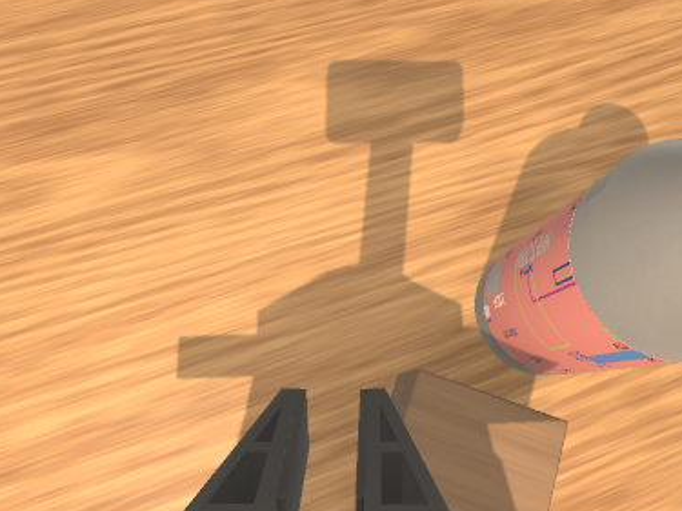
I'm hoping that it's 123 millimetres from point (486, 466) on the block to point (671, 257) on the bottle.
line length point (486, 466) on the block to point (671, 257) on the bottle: 101 millimetres
